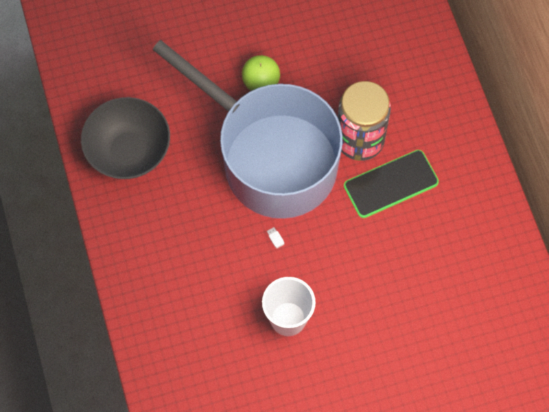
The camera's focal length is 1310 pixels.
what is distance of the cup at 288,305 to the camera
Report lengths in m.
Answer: 2.17 m.
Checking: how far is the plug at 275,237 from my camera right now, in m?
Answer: About 2.21 m.
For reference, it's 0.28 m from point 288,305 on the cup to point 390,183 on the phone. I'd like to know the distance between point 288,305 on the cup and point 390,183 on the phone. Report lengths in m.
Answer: 0.28 m
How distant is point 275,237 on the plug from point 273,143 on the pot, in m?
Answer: Straight line: 0.18 m.
